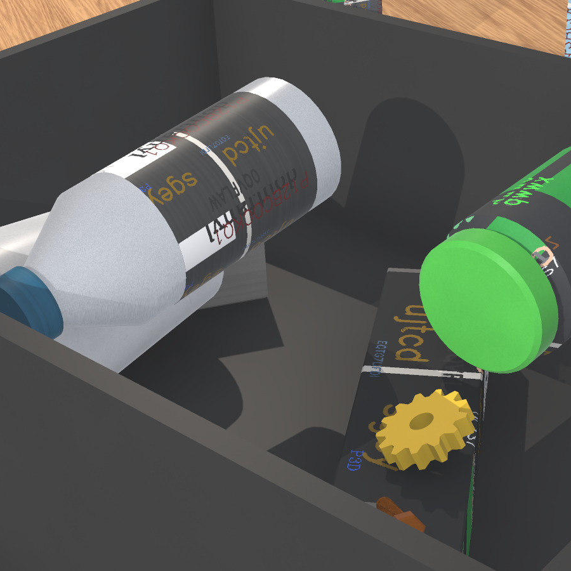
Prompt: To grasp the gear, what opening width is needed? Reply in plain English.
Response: The gear has a width of 3.5 cm.

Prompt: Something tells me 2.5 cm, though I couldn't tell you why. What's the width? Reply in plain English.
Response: Edge to edge, the gear spans 3.5 cm.

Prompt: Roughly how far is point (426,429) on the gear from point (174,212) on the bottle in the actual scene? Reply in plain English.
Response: The Euclidean distance from point (426,429) on the gear to point (174,212) on the bottle measures 12.2 cm.

